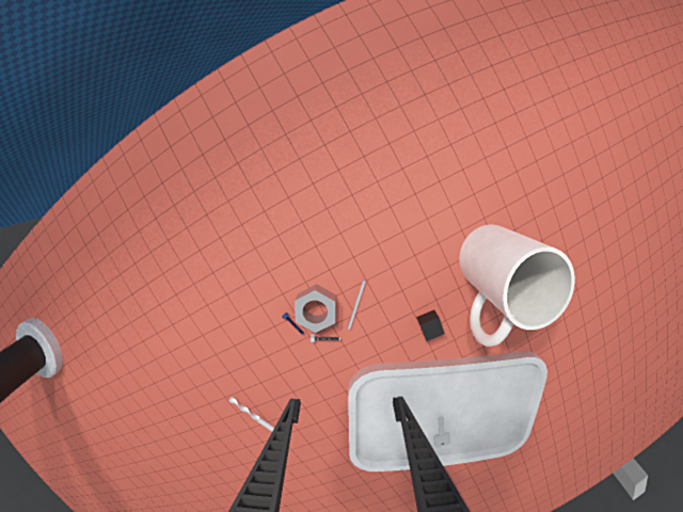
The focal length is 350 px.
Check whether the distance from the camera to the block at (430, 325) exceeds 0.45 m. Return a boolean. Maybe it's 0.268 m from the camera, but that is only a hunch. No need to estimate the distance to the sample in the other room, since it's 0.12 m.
False

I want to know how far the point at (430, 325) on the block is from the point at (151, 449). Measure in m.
0.436 m

